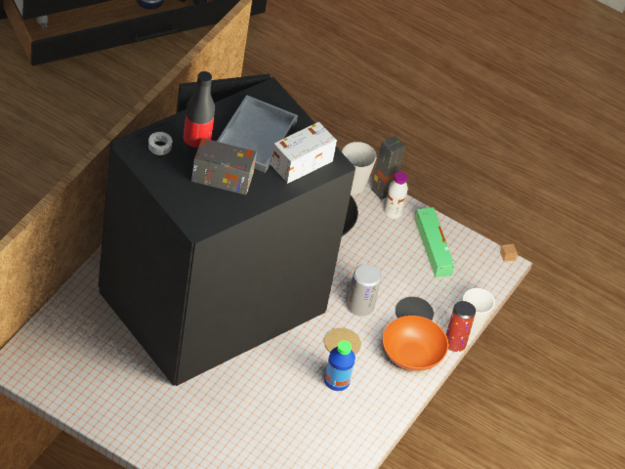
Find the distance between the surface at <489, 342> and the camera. 6.36 m
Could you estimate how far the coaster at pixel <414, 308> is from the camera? 5.55 m
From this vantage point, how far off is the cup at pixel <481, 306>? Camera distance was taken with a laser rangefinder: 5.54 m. 5.54 m
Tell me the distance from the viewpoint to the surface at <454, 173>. 6.74 m
